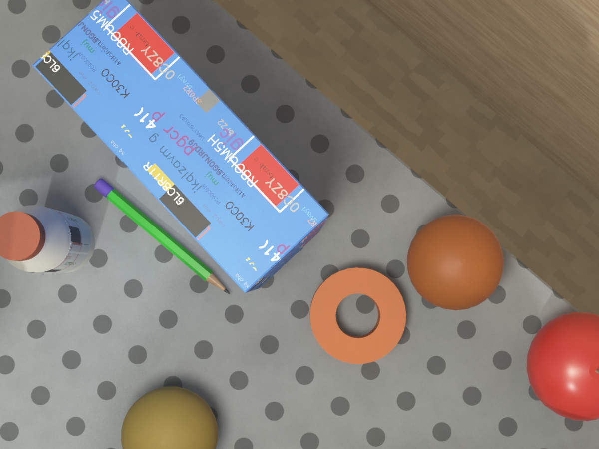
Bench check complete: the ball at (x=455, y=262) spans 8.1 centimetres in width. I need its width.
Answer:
8.1 centimetres
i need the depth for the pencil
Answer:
86.4 centimetres
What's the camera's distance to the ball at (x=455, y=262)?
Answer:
79.1 centimetres
